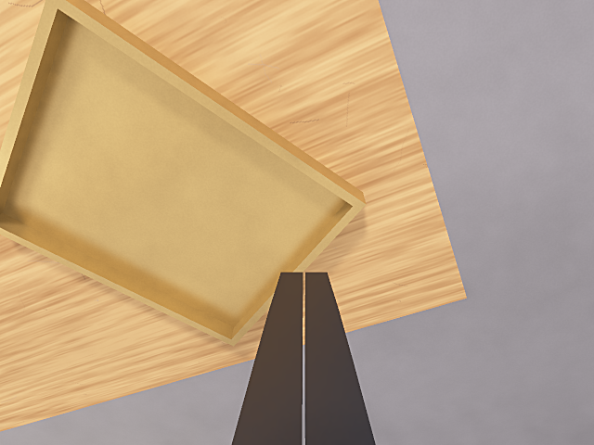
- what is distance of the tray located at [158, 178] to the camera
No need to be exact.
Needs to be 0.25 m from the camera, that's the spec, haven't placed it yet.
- 0.18 m.
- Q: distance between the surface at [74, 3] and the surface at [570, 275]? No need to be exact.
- I get 0.27 m.
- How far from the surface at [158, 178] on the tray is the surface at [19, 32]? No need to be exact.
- roughly 0.08 m
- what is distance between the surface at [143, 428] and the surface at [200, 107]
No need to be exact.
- approx 0.27 m
